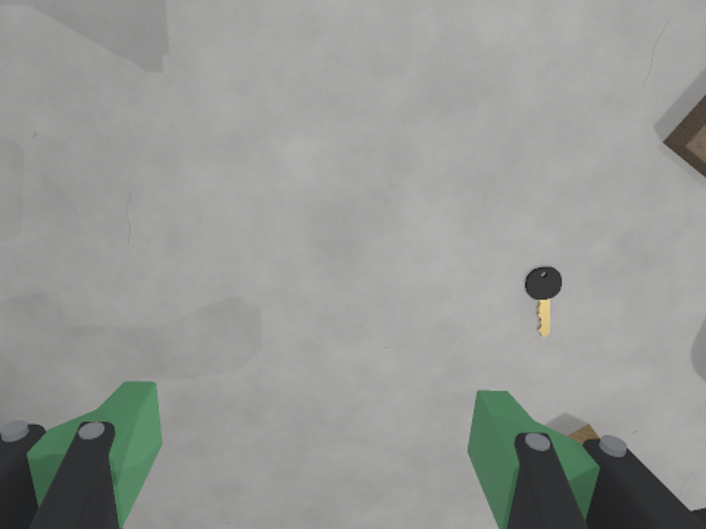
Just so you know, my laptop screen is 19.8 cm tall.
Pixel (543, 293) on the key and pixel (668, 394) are 13.1 cm apart.
